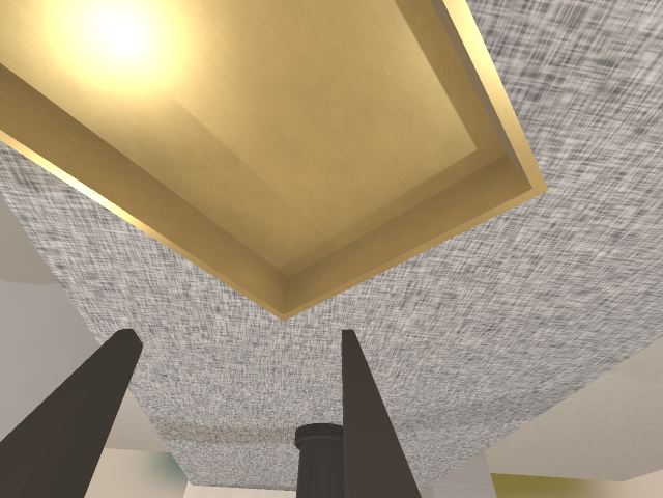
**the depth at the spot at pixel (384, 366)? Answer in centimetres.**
37

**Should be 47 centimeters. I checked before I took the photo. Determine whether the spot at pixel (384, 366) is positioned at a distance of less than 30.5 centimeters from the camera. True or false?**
false

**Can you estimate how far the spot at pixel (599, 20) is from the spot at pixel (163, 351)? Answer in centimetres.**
53.6

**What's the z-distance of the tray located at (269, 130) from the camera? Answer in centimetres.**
22.9

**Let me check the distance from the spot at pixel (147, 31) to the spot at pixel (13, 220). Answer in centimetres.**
88.9

